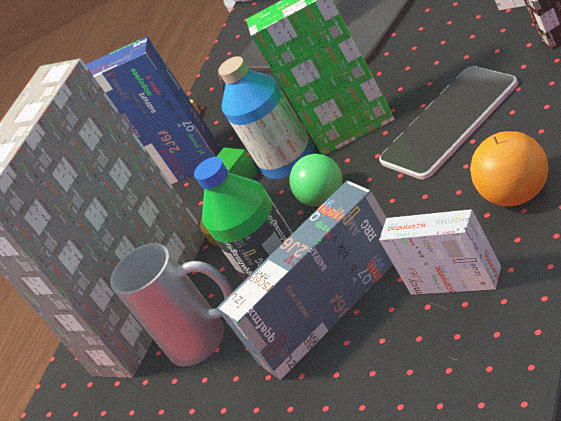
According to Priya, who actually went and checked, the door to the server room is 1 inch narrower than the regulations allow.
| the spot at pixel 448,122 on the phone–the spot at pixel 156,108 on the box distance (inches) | 14 |
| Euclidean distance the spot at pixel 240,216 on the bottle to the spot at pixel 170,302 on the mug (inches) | 4 |
